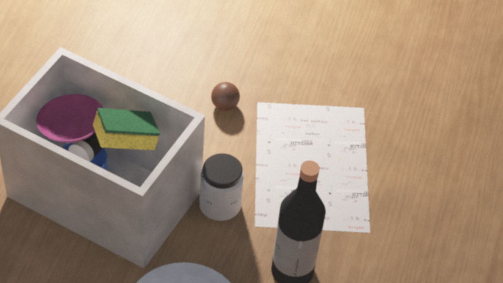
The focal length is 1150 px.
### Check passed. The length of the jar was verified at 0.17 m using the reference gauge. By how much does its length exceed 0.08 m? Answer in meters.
0.09

